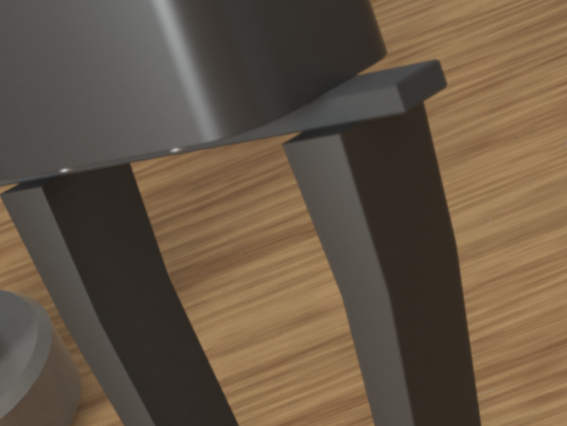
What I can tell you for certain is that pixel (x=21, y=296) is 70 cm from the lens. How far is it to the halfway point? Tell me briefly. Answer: It works out to 35 cm.
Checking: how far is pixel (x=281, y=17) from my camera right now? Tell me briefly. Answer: It's 34.6 cm away.
